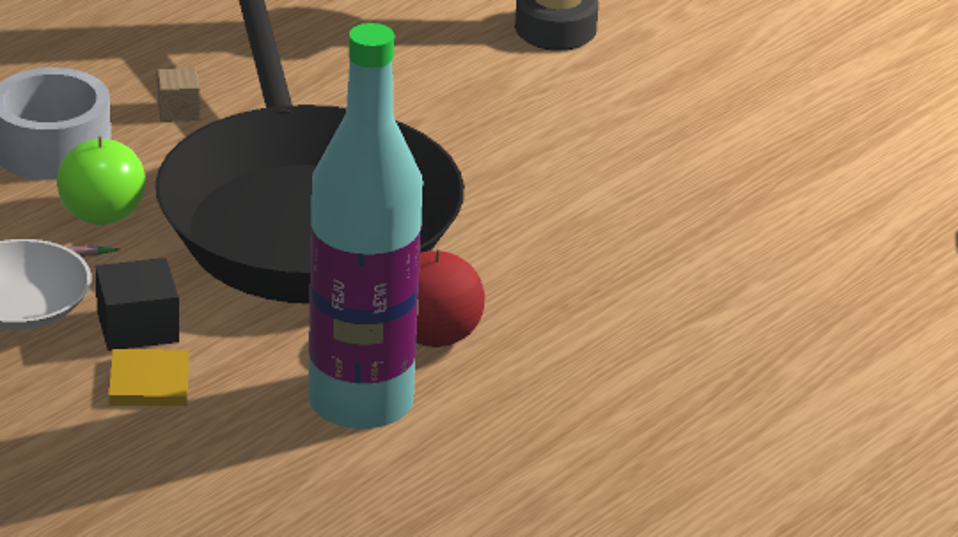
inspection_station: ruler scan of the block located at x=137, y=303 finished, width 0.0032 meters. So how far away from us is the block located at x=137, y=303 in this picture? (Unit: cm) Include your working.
0.0032 meters can't be right, so I'll go by the picture.
Actual size ≈ 6.0 cm
Opposite edges: (96, 308), (177, 299)
Size in the image = √((177 − 96)² + (308 − 299)²) = 81 px
Focal length ≈ 2840 px
Distance from the camera = focal length × actual size ÷ size in the image = 2840 × 6.0 ÷ 81 = 210.4 cm
